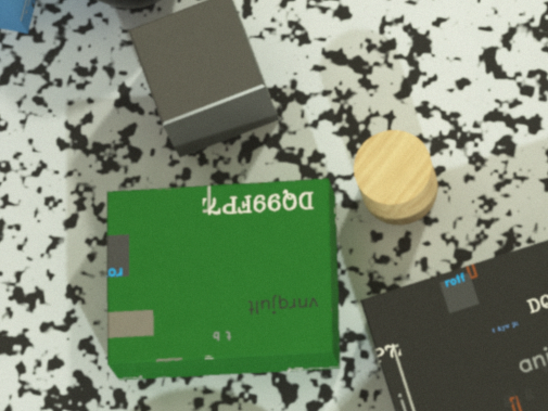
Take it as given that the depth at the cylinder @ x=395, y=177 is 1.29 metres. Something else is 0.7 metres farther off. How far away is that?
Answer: 1.99 metres
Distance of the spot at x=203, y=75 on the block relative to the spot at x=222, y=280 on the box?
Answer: about 0.08 metres
